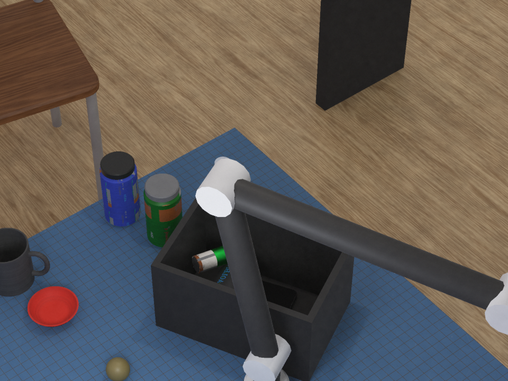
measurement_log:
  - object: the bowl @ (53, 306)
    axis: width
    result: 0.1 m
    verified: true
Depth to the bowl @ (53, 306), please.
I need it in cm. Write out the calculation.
True size = 10.0 cm (your figure)
Edge pixels: (27, 306), (78, 306)
Size in pixels = 78 − 27 = 51 px
Focal length ≈ 1270 px
Depth = focal length × true size / size in pixels = 1270 × 10.0 / 51 = 249.0 cm
